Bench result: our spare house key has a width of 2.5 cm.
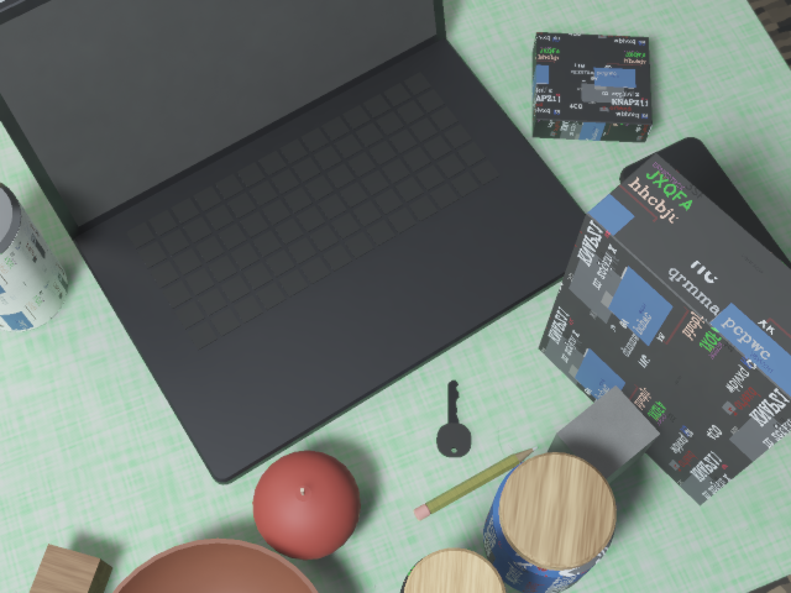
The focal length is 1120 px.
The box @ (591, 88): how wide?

Approx. 9.1 cm

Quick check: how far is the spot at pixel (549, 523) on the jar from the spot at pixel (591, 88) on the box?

Approx. 36.6 cm

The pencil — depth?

Approx. 76.5 cm

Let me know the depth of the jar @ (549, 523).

Approx. 65.9 cm

